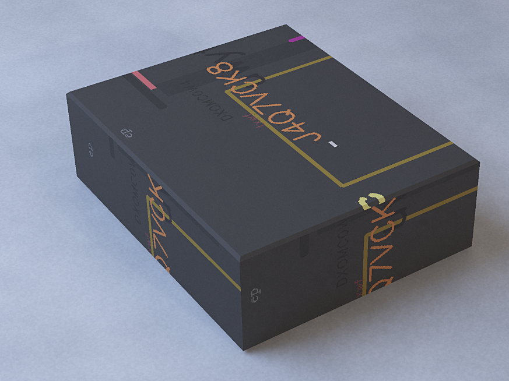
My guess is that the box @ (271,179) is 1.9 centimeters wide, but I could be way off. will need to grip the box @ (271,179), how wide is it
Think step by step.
Distance from the camera ≈ 31.3 cm
Edge pixels: (131, 232), (403, 107)
Span in pixels = sqrt((403 - 131)^2 + (232 - 107)^2) = 299 px
Focal length ≈ 1250 px
Physical span = distance from the camera * span in pixels / focal length = 31.3 * 299 / 1250 = 7.5 cm
